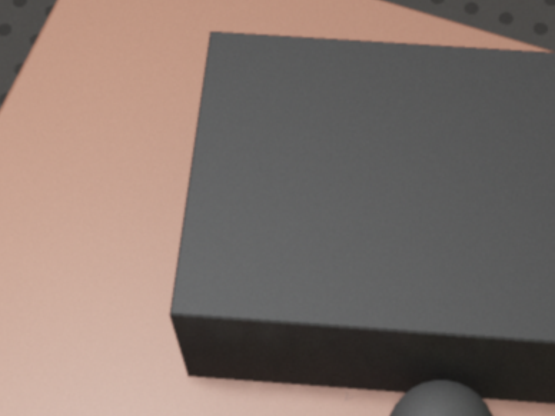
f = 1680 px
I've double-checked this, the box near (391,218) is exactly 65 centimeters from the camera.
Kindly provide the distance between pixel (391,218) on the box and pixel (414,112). approximately 4.8 centimeters
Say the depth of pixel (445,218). approximately 64.9 centimeters
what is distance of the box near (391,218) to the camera 65 centimeters
